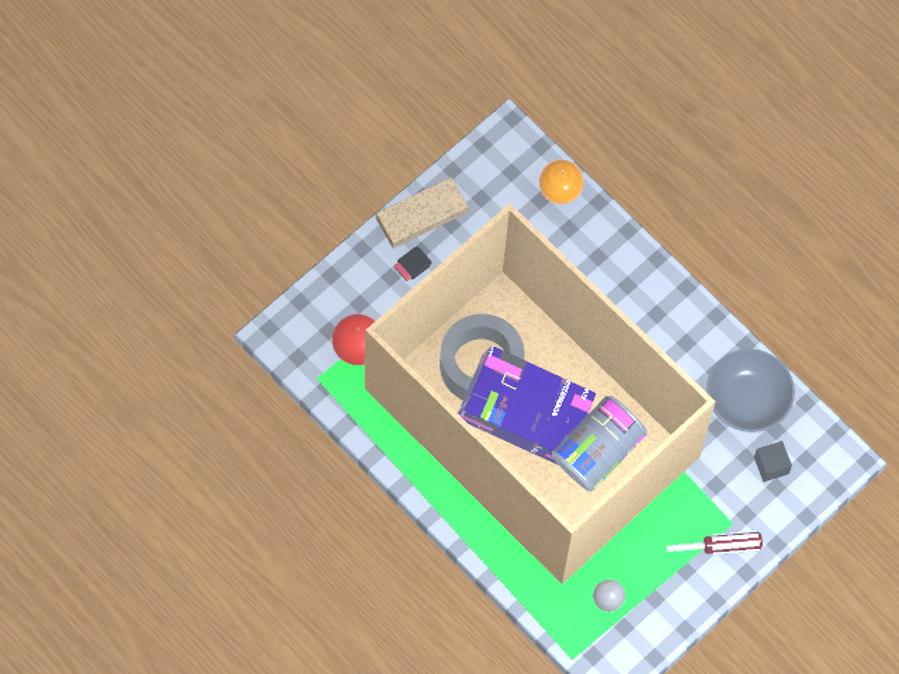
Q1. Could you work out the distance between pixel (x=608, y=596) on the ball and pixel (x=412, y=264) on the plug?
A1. 54 centimeters

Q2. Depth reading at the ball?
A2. 495 centimeters

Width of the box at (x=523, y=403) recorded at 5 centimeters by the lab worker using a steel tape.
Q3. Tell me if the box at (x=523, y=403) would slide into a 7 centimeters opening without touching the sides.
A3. yes

